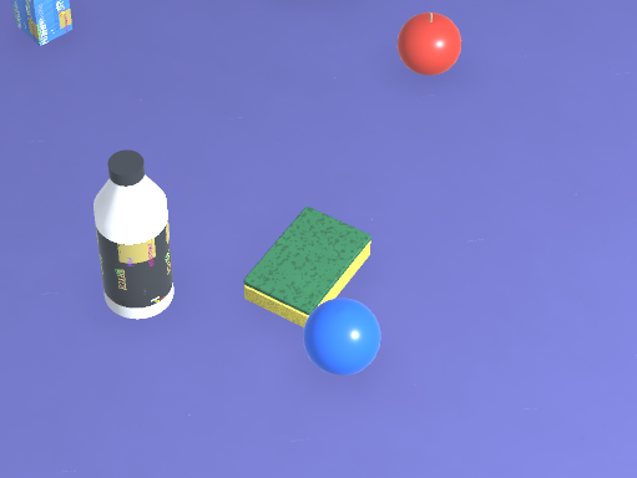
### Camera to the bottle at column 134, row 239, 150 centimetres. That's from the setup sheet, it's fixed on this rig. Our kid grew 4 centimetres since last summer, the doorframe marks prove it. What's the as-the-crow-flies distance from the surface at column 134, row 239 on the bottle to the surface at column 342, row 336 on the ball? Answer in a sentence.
Measured point to point, the surface at column 134, row 239 on the bottle and the surface at column 342, row 336 on the ball are 19 centimetres apart.

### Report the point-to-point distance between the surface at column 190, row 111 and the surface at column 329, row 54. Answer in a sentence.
The surface at column 190, row 111 and the surface at column 329, row 54 are 16 centimetres apart.

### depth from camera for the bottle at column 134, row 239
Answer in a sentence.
The bottle at column 134, row 239 has a depth from the camera of 150 centimetres.

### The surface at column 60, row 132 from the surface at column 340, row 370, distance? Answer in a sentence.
A string stretched from the surface at column 60, row 132 to the surface at column 340, row 370 would measure 40 centimetres.

